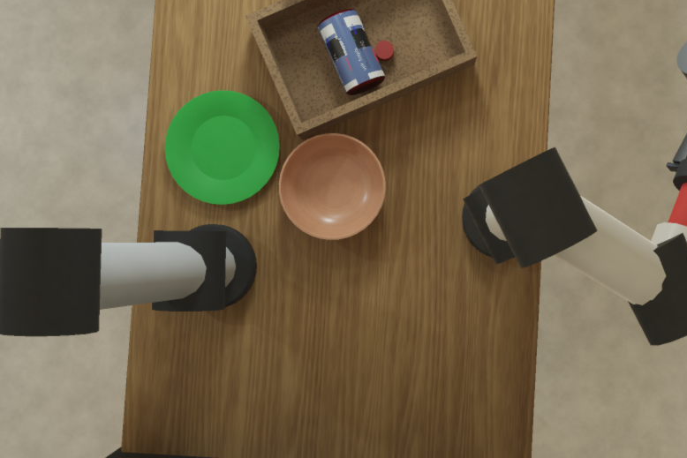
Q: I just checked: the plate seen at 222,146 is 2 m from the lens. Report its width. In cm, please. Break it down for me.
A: Depth = 200.0 cm (your figure)
Opposite edges: (181, 187), (262, 107)
Apparent span = √((262 − 181)² + (187 − 107)²) = 114 px
Focal length ≈ 1010 px
Actual span = depth × apparent span ÷ focal length = 200.0 × 114 ÷ 1010 = 22.6 cm
